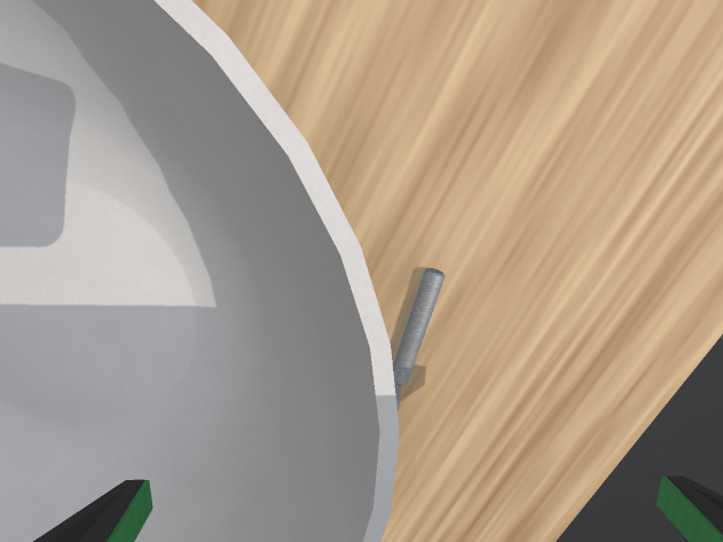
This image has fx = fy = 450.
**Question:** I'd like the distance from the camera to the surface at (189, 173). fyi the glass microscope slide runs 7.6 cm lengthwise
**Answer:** Estimated at 10 cm.

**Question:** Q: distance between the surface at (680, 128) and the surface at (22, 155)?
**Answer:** Just about 15.9 cm.

